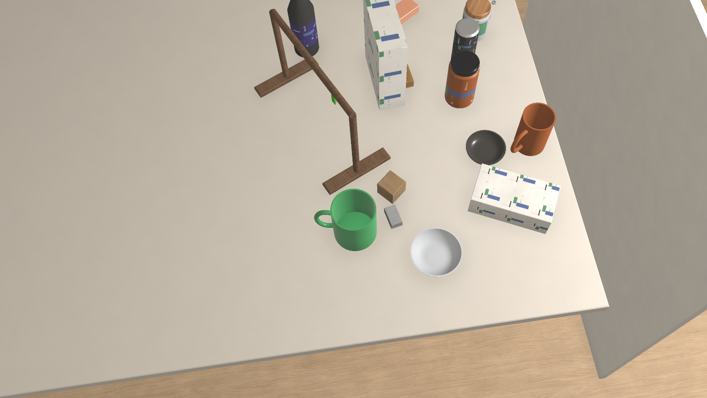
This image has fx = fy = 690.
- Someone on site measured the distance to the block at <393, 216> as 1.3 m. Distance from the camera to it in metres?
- 1.3 m.
